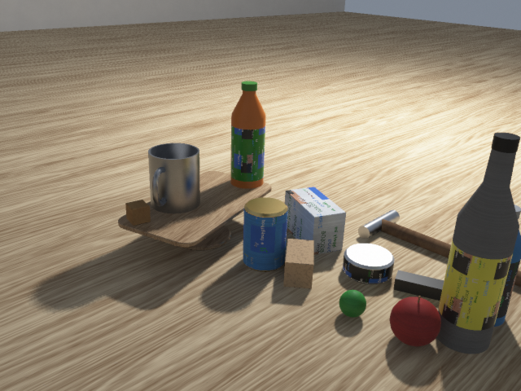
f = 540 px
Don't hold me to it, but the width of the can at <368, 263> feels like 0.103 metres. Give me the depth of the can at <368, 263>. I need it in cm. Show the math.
True size ≈ 8.1 cm
Opposite edges: (343, 260), (392, 267)
Size in pixels = √((392 - 343)² + (267 - 260)²) = 49 px
Depth = focal length · true size / size in pixels = 540 · 8.1 / 49 = 89.3 cm
